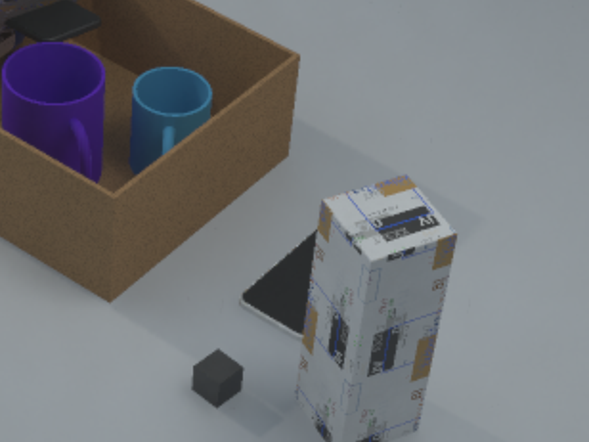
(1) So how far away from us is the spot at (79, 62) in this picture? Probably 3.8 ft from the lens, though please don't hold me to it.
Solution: About 5.7 ft
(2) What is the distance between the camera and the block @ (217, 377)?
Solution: About 5.1 ft
